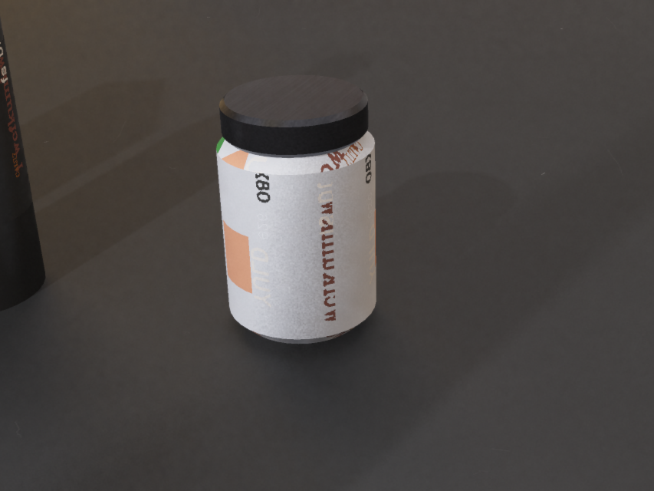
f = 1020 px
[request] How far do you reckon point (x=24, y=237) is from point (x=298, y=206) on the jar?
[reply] Roughly 14.1 cm
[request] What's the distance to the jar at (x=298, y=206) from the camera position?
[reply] Roughly 38.8 cm
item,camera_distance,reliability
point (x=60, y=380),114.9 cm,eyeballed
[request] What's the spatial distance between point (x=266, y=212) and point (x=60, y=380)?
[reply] Roughly 10.7 cm
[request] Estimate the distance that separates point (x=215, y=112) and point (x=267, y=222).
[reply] Roughly 30.3 cm
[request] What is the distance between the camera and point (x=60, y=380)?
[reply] Roughly 40.4 cm
